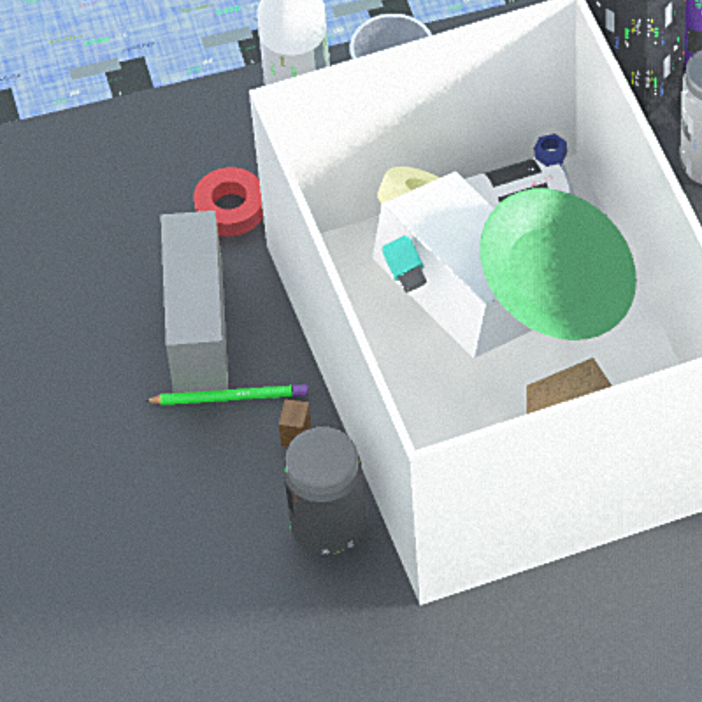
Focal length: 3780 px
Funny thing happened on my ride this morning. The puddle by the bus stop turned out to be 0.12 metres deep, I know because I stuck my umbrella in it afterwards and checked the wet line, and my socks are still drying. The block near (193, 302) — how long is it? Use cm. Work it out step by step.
Distance from the camera ≈ 327.6 cm
Edges: (189, 213), (198, 390)
Span in the image = √((198 − 189)² + (390 − 213)²) = 177 px
Physical span = distance from the camera × span in the image ÷ focal length = 327.6 × 177 ÷ 3780 = 15.3 cm
